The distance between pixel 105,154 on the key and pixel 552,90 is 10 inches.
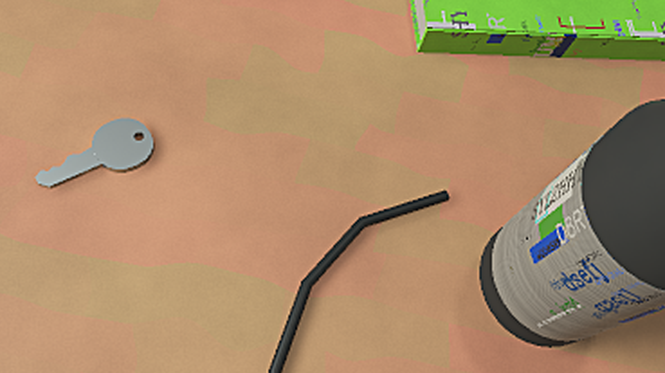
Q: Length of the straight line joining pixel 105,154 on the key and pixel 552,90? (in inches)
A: 10 inches
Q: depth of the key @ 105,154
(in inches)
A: 12.6 inches
